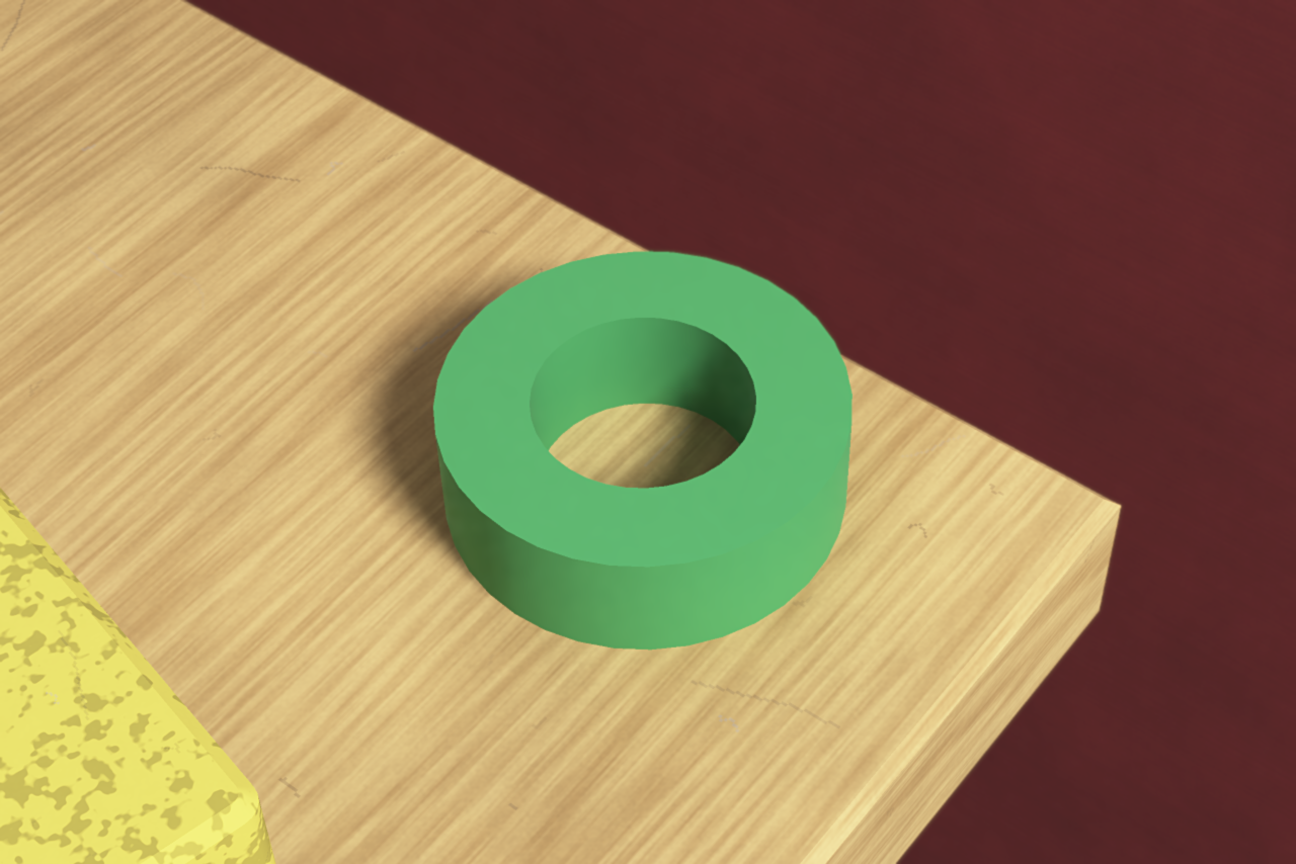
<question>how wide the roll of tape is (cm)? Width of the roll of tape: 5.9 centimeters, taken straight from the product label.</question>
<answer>5.9 centimeters</answer>
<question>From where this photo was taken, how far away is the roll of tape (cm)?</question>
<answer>33.6 centimeters</answer>
